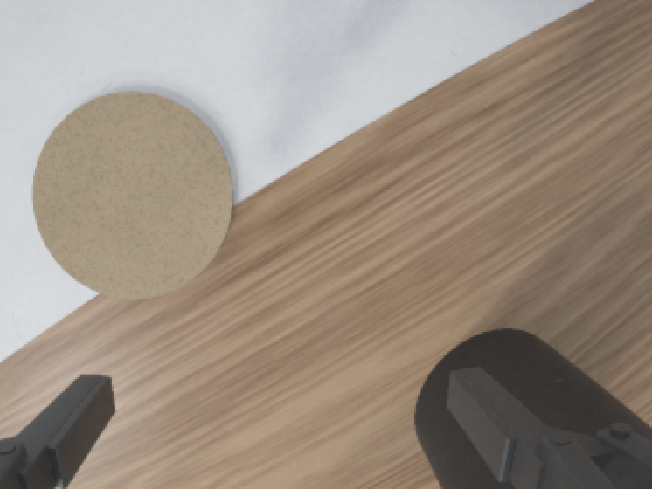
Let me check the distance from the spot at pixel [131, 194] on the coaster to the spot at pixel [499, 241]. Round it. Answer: Roughly 6 inches
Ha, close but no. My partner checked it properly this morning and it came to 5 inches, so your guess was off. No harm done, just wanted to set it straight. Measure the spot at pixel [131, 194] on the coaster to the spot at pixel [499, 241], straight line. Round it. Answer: 5 inches
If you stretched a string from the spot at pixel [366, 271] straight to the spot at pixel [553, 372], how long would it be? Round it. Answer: Roughly 3 inches
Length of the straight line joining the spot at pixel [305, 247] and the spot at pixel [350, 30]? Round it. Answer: Roughly 3 inches
